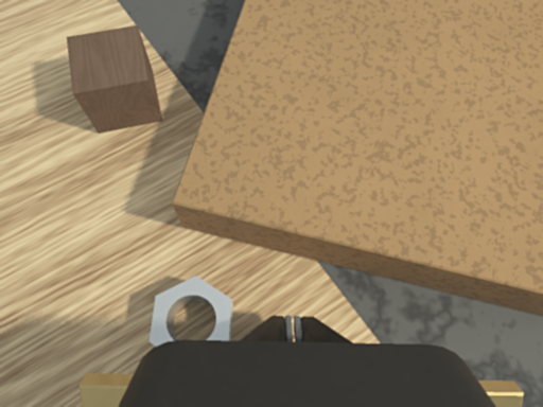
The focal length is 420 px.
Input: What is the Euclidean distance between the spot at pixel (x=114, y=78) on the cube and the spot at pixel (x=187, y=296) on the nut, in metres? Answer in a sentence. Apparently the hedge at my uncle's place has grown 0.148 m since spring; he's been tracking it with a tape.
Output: The vector from the spot at pixel (x=114, y=78) on the cube to the spot at pixel (x=187, y=296) on the nut has a length of 0.106 m.
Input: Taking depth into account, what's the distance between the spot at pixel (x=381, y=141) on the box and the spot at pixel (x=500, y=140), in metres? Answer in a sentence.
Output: In the real scene, the spot at pixel (x=381, y=141) on the box and the spot at pixel (x=500, y=140) are separated by 0.056 m, point to point.
